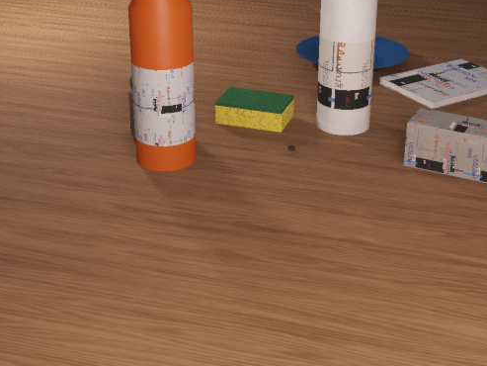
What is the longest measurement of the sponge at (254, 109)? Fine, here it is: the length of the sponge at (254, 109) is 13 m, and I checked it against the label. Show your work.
13 m can't be right, so I'll go by the picture.
Depth ≈ 138.5 cm
Endpoints: (215, 104), (292, 114)
Apparent size = √((292 − 215)² + (114 − 104)²) = 78 px
Focal length ≈ 850 px
Actual size = depth × apparent size ÷ focal length = 138.5 × 78 ÷ 850 = 12.7 cm
